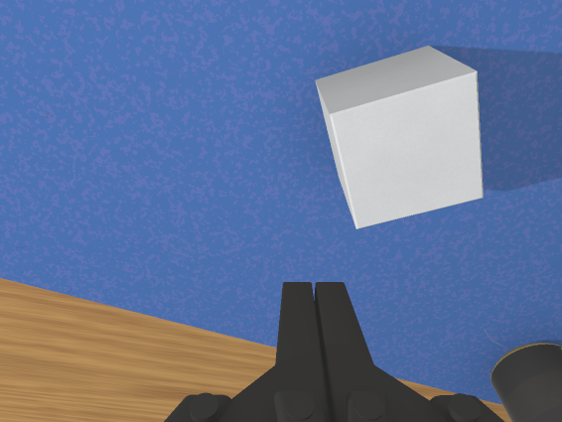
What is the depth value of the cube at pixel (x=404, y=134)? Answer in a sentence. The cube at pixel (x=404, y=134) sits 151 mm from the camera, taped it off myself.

The answer is 151 mm.

